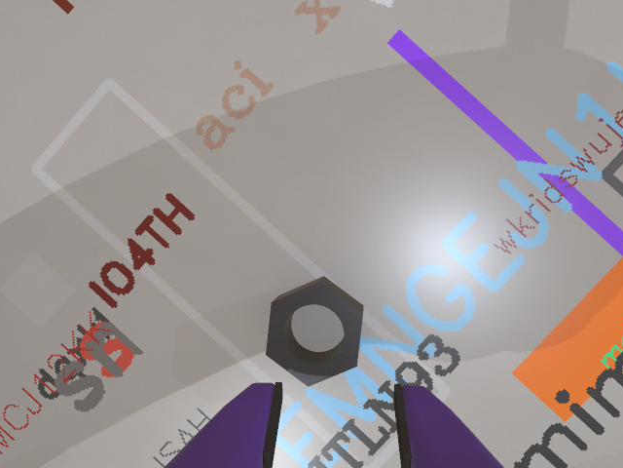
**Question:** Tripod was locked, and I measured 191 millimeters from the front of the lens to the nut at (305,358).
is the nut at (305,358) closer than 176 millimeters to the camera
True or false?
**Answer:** False

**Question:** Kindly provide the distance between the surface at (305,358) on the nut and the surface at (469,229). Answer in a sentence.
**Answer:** The distance from the surface at (305,358) on the nut to the surface at (469,229) is 71 millimeters.

